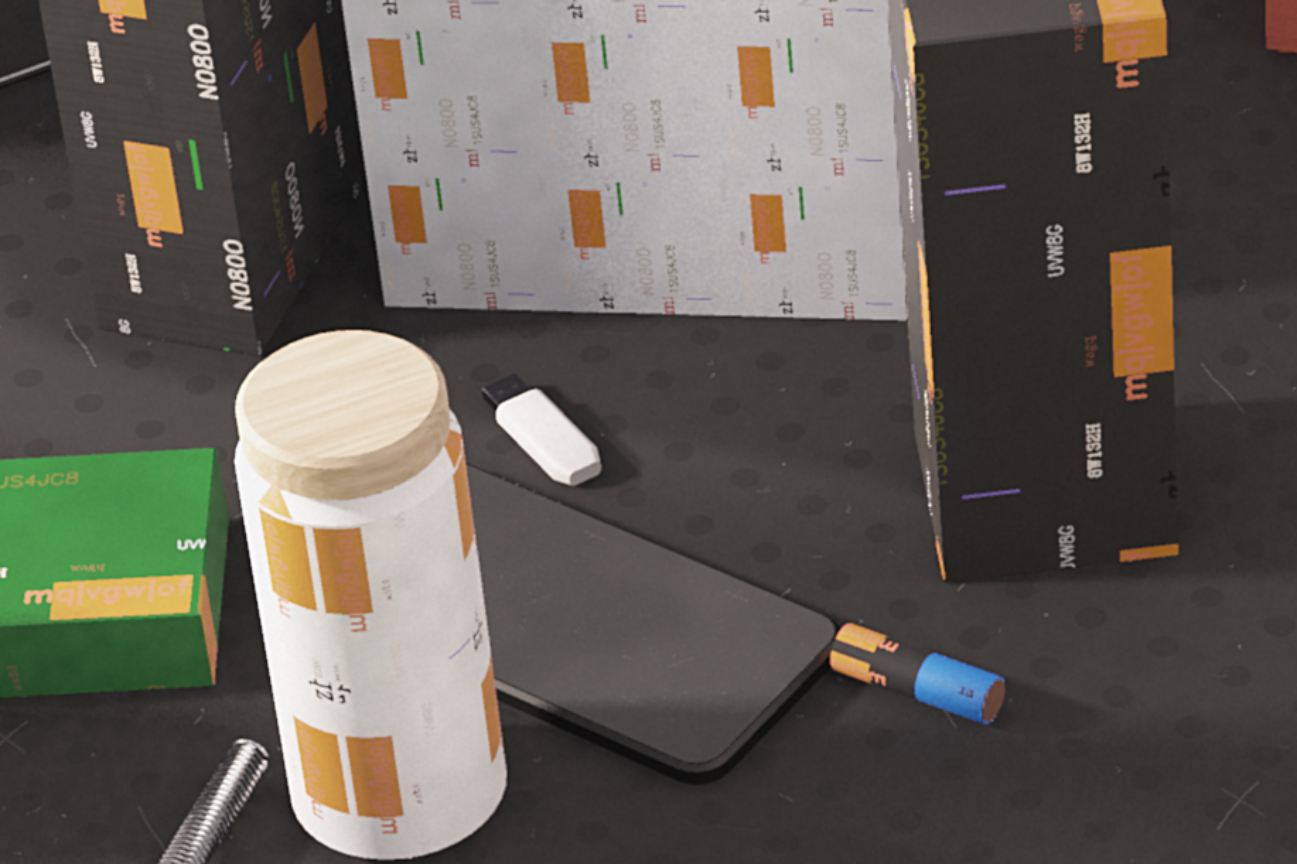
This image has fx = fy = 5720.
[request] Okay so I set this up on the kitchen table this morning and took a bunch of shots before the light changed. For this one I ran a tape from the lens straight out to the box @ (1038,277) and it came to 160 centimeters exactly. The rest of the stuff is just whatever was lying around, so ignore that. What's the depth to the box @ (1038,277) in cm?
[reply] 160
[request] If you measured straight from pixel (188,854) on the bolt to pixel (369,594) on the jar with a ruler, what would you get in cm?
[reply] 11
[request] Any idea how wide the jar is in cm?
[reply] 6
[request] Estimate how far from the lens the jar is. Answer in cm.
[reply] 153
